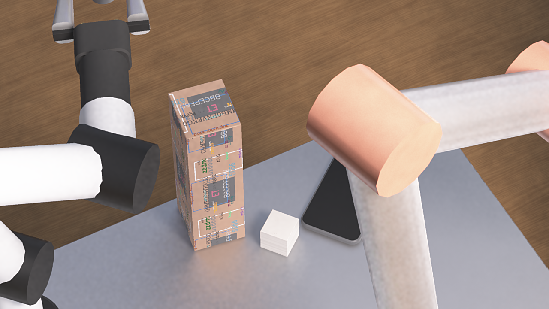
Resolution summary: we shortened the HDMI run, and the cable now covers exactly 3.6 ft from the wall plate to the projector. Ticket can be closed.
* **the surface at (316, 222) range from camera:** 7.2 ft.
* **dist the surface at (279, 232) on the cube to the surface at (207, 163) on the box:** 0.5 ft.
